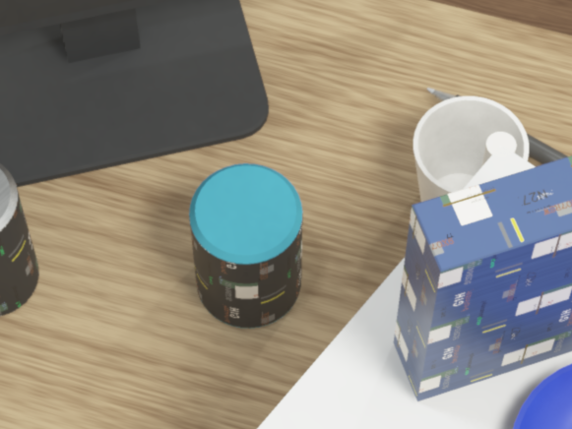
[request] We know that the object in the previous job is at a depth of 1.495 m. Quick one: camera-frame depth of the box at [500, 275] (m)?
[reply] About 0.849 m.
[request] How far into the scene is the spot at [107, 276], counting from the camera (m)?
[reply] That's 1.246 m.
